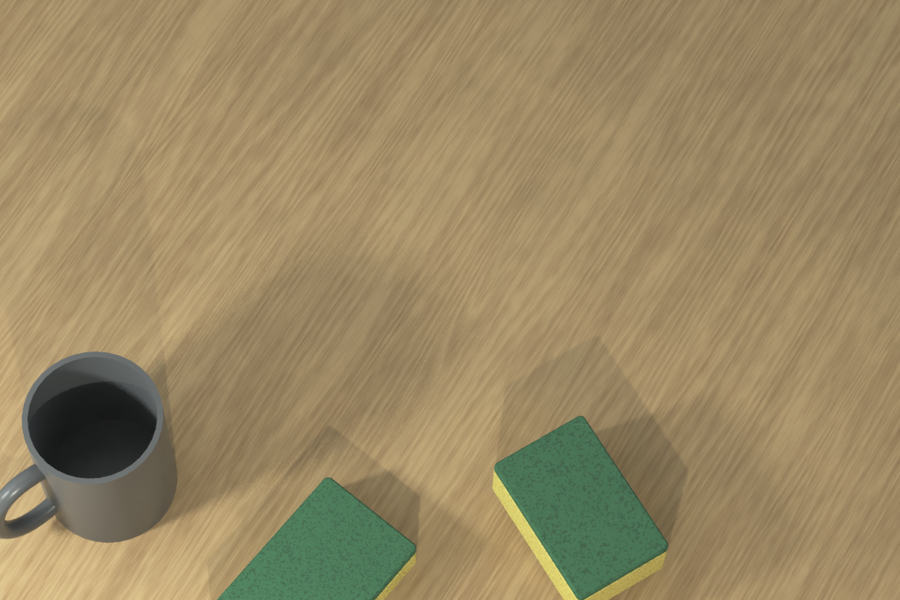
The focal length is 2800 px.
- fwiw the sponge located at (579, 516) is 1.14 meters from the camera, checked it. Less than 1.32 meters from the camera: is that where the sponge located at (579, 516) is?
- Yes.
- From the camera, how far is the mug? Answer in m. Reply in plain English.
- 1.18 meters from the camera.
